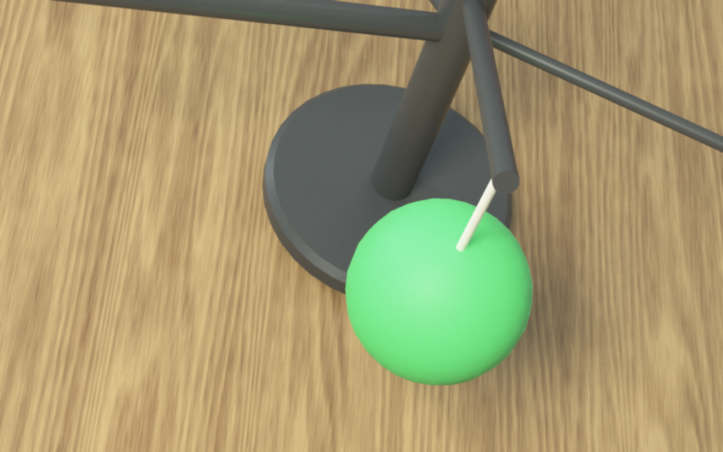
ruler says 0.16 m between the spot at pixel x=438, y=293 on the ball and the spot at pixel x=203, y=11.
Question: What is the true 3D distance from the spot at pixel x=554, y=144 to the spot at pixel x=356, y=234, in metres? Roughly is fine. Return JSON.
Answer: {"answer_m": 0.15}

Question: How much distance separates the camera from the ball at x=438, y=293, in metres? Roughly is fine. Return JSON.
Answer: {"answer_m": 0.61}

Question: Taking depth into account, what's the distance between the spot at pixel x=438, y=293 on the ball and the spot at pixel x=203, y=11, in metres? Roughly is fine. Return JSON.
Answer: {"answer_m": 0.16}

